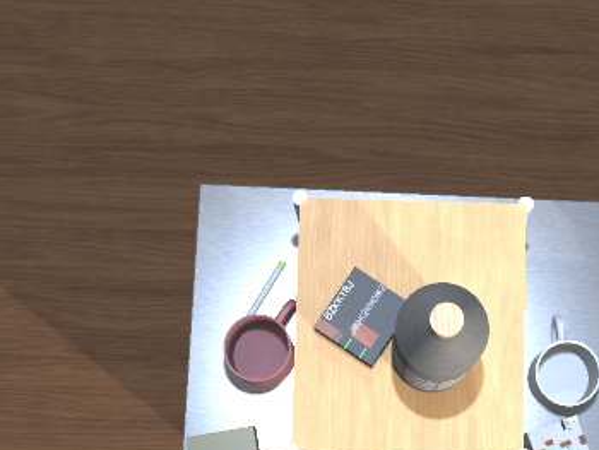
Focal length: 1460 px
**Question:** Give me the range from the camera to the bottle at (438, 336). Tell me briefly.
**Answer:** Roughly 1.28 metres from the viewpoint.

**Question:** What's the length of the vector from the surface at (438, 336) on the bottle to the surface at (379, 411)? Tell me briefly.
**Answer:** Around 0.31 metres, point to point.

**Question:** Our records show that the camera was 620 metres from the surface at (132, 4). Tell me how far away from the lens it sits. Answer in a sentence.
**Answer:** It looks closer to 2.8 metres, so I'd double-check that 620 metres.

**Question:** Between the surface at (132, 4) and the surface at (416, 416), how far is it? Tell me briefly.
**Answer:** Approximately 1.45 metres.

